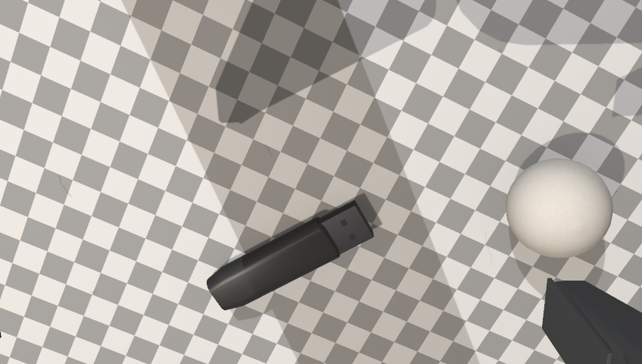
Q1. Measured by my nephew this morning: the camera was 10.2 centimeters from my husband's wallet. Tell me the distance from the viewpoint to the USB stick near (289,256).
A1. 17.5 centimeters

